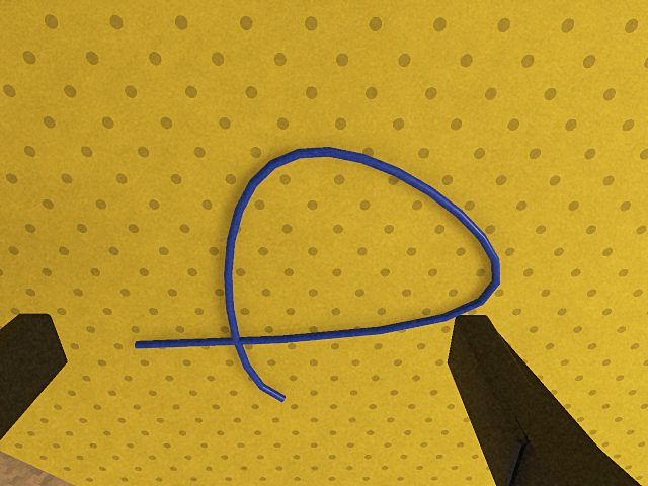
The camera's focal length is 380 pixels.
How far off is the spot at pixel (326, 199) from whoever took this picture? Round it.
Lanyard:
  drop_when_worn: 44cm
16cm
